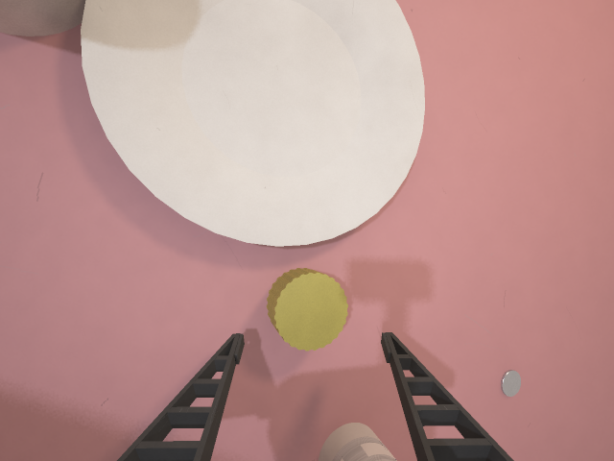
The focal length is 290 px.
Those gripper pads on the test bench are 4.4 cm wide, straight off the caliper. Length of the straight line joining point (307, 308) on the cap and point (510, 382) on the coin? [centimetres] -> 20.7 cm
